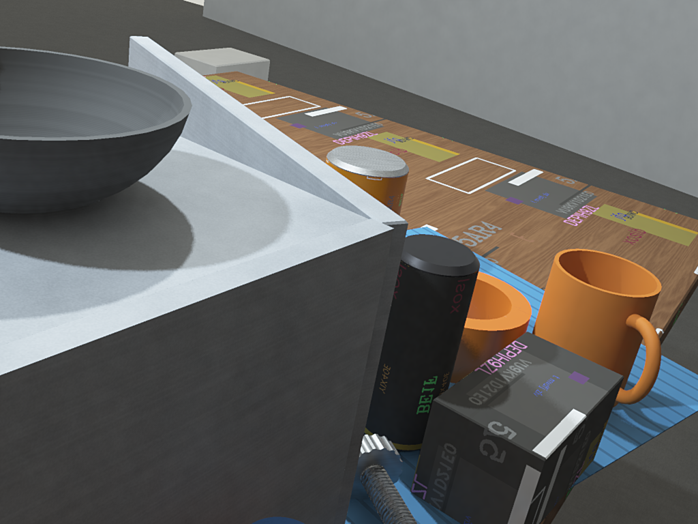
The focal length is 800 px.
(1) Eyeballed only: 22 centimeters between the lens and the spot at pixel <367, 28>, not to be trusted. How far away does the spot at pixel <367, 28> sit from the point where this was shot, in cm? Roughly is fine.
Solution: I'd say 469 centimeters.
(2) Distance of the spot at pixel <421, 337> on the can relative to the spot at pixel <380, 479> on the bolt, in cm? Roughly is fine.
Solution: approx 9 centimeters
